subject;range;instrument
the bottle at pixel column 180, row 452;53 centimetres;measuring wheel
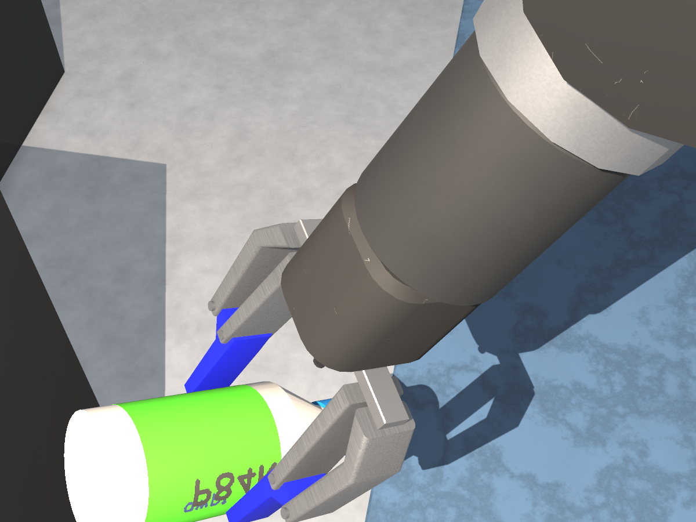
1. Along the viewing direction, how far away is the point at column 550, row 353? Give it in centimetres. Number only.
102.8
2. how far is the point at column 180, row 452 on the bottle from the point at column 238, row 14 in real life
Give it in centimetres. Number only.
315.4
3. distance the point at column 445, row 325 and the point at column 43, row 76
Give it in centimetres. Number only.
298.5
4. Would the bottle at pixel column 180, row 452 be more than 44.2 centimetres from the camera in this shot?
yes
